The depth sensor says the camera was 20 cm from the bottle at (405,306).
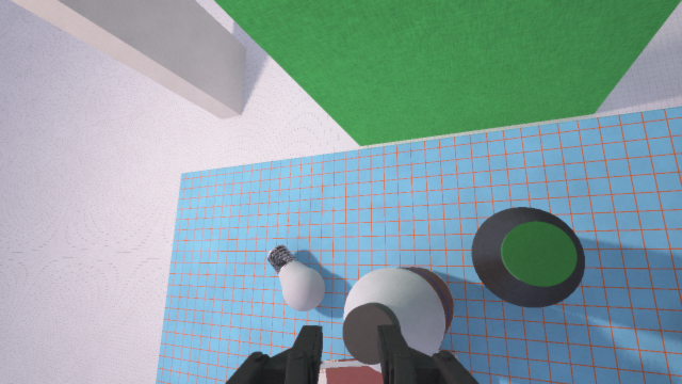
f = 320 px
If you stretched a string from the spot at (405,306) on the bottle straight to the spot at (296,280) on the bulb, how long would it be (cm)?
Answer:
around 16.4cm
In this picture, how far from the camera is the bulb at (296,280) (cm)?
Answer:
around 33.7cm
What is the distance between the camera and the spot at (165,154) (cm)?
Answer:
around 187.5cm
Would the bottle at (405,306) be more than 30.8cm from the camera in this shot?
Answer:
no
